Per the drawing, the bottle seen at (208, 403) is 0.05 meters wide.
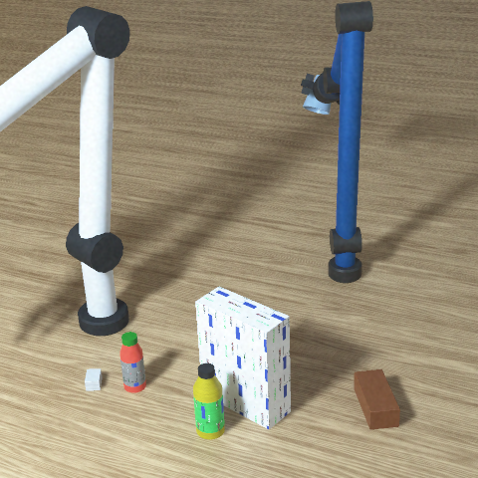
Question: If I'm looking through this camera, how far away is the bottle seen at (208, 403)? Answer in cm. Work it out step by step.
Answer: Real span ≈ 5.0 cm (as stated)
Edge pixels: (194, 402), (222, 400)
Apparent span = √((222 - 194)² + (402 - 400)²) = 28 px
Focal length ≈ 930 px
Depth = focal length × real span / apparent span = 930 × 5.0 / 28 = 166.1 cm
